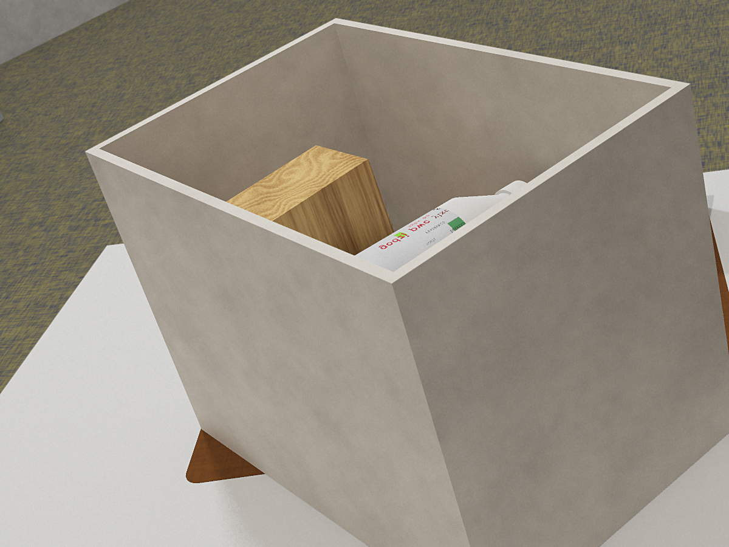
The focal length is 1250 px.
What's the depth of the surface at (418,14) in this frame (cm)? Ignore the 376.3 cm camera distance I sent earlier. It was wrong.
327.1 centimetres
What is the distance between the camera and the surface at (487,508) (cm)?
61.5 centimetres
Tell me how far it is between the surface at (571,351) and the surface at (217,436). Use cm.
31.4 centimetres
